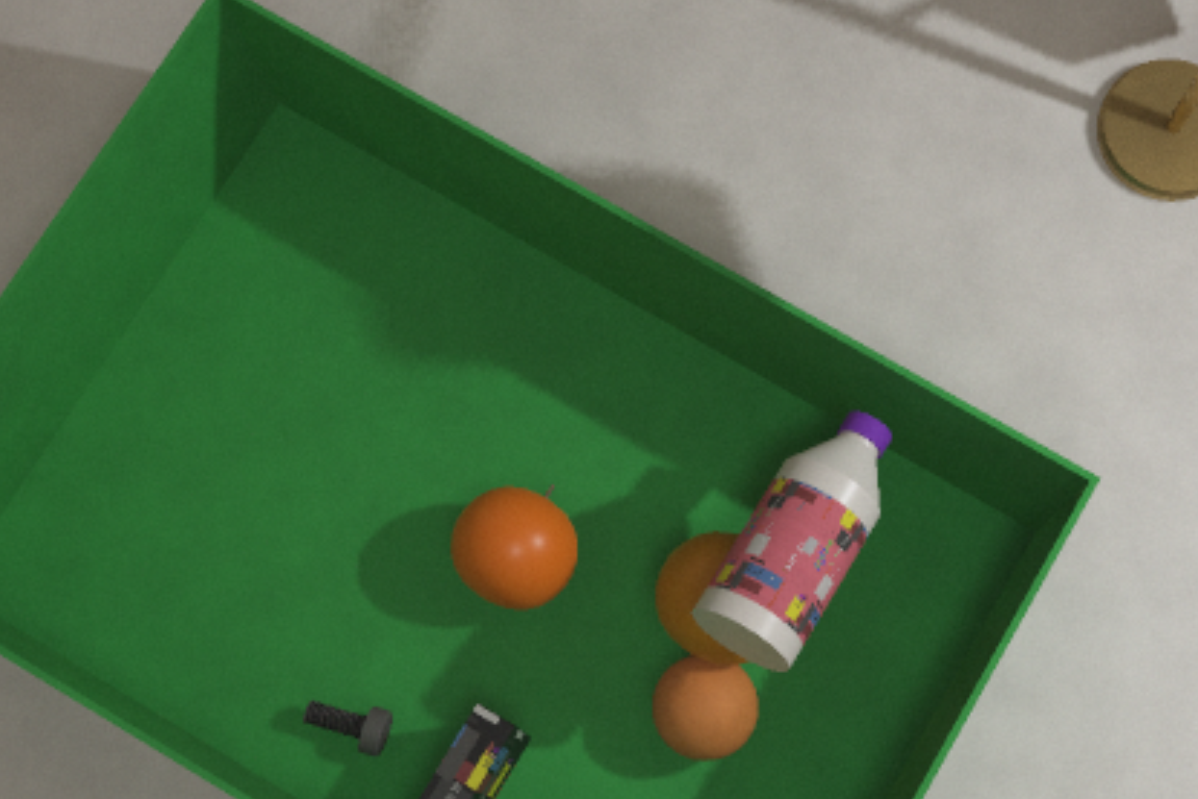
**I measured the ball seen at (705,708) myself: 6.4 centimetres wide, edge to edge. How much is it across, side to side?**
6.4 centimetres

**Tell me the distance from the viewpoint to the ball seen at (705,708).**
about 113.1 centimetres

